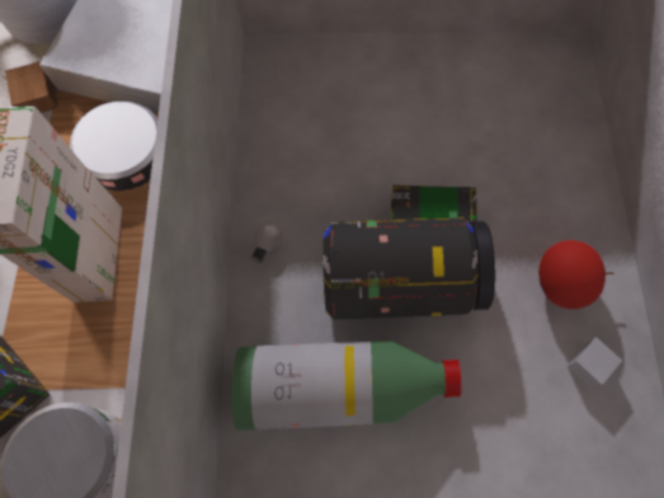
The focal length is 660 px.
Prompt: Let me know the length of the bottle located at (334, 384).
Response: 181 mm.

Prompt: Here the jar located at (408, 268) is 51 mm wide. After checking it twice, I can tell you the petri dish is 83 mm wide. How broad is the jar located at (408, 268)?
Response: 51 mm.

